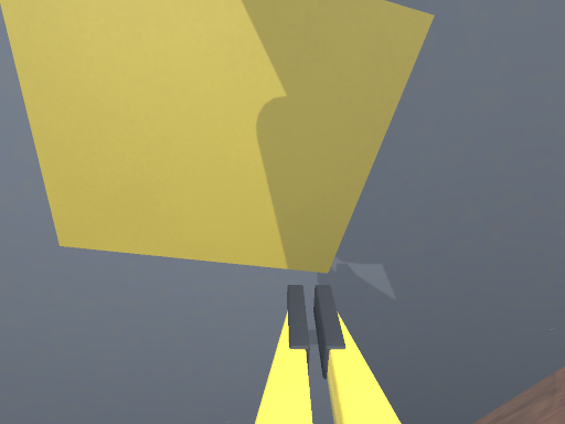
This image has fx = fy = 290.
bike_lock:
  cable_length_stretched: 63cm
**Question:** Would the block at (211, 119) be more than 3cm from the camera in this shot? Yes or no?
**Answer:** Yes.

